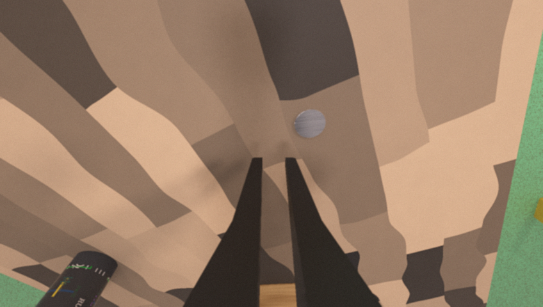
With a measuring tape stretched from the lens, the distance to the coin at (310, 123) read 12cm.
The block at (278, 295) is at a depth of 21.6cm.
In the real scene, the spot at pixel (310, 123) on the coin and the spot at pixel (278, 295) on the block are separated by 19cm, point to point.
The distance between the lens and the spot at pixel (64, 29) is 9.5cm.
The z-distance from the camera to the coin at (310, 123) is 12cm.
